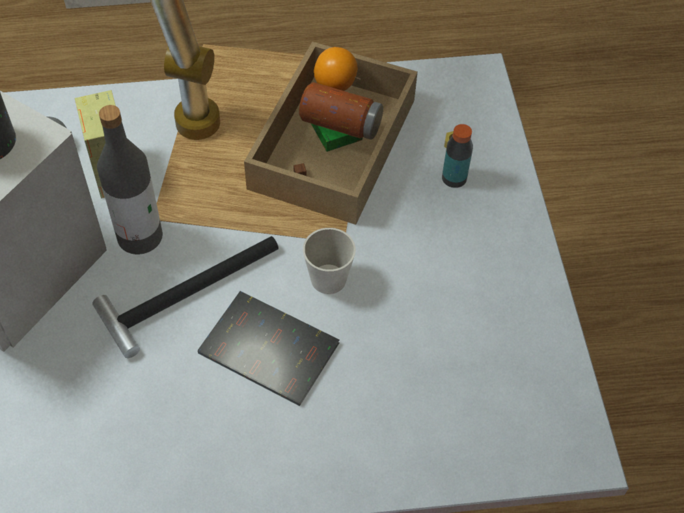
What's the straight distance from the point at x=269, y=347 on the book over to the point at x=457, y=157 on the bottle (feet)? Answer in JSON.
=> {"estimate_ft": 1.5}
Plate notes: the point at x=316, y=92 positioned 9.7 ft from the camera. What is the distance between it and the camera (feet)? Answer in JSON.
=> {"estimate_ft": 9.7}
